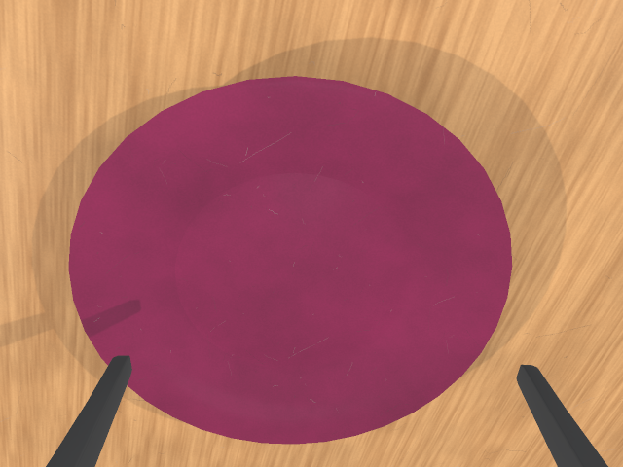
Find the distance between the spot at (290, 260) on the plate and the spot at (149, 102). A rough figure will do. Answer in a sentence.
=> Measured point to point, the spot at (290, 260) on the plate and the spot at (149, 102) are 9 centimetres apart.
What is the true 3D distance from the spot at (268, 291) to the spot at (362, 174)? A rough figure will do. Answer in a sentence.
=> Measured point to point, the spot at (268, 291) and the spot at (362, 174) are 7 centimetres apart.
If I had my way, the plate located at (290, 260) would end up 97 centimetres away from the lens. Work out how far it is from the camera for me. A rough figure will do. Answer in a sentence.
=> The depth at the plate located at (290, 260) is 23 centimetres.
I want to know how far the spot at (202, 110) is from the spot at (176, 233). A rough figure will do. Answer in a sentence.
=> The vector from the spot at (202, 110) to the spot at (176, 233) has a length of 6 centimetres.
